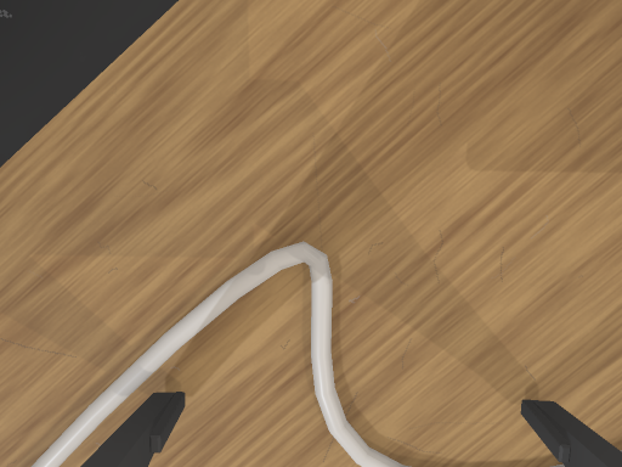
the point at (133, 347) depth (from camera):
127 mm
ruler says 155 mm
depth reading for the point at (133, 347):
155 mm
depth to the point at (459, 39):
144 mm
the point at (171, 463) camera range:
159 mm
